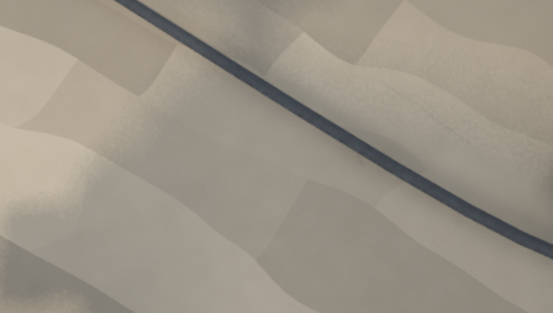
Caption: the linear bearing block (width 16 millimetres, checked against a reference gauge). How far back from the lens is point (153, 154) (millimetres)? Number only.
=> 251
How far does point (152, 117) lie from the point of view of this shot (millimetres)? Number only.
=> 257
